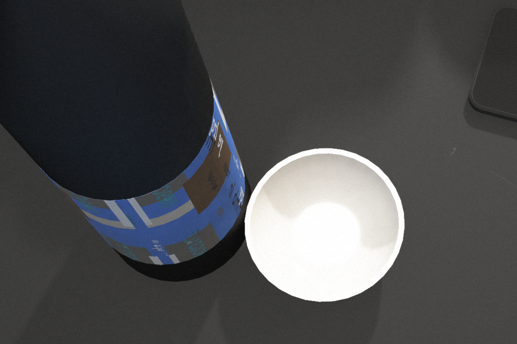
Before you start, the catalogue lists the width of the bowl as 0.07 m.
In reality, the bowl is 0.07 m wide.
